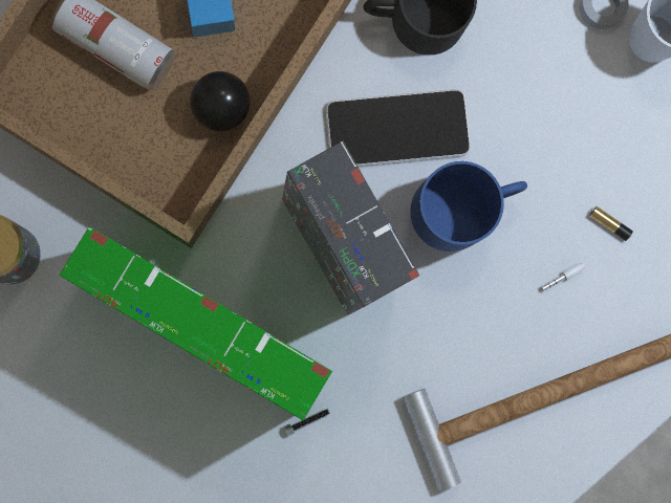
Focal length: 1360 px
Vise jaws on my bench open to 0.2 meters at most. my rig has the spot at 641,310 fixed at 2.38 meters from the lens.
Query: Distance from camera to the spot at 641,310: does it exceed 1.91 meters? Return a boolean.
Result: True
